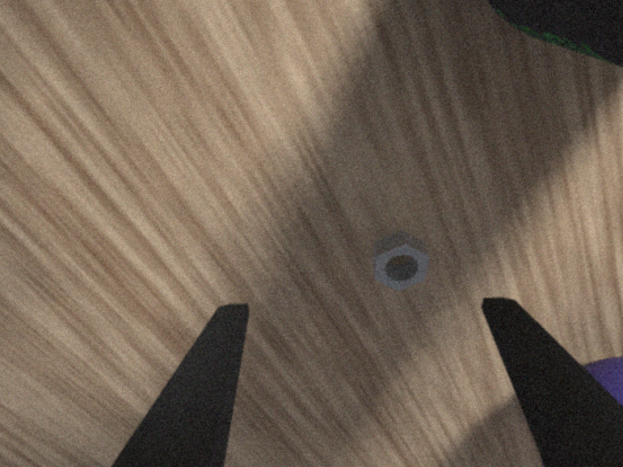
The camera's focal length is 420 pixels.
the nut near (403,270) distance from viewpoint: 5.4 inches.
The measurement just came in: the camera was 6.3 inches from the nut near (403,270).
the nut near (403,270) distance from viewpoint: 6.3 inches.
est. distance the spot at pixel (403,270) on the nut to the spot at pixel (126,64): 4.6 inches.
